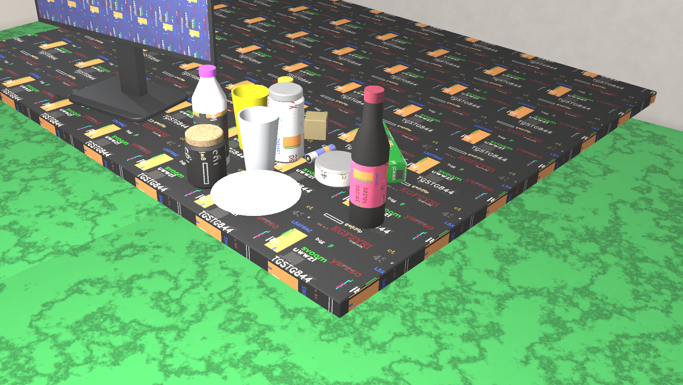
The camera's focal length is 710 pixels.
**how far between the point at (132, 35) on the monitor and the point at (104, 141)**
24.3 centimeters

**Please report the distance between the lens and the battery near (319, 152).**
134.1 centimeters

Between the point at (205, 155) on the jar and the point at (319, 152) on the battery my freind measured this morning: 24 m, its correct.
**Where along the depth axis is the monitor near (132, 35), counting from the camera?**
146.6 centimeters

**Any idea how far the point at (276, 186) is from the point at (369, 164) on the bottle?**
22 centimeters

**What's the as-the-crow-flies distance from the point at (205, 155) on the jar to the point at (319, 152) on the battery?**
24 m can't be right. It looks like about 23.6 centimeters.

